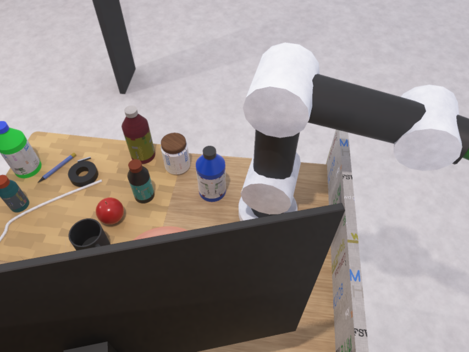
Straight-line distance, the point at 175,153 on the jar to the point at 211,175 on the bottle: 13 cm.
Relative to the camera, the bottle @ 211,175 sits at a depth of 88 cm.
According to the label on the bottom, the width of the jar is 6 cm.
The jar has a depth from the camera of 89 cm.
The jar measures 6 cm across.
